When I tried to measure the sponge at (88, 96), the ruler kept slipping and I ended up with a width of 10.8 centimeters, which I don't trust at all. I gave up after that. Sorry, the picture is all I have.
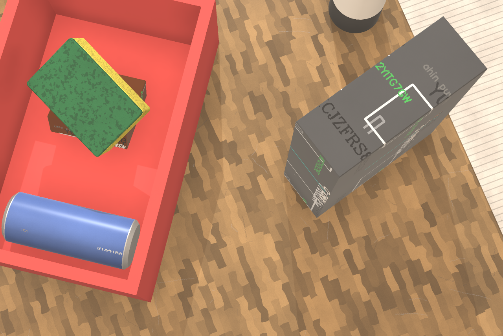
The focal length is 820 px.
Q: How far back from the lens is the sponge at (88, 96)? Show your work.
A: Actual size ≈ 7.3 cm
Endpoints: (61, 120), (114, 70)
Size in pixels = sqrt((114 - 61)^2 + (120 - 70)^2) = 73 px
Distance from the camera = focal length * actual size / size in pixels = 820 * 7.3 / 73 = 82.0 cm
